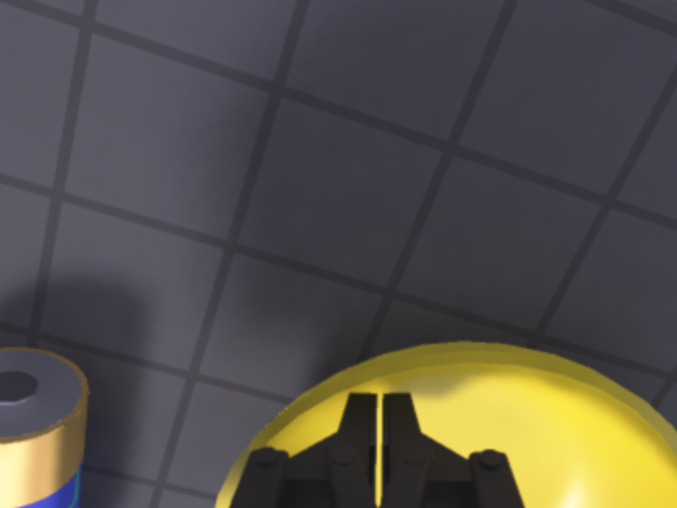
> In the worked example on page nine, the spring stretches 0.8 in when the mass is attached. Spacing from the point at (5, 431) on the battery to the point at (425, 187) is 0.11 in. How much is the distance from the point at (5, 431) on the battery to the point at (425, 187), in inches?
It looks closer to 4.1 in, so I'd double-check that 0.11 in.
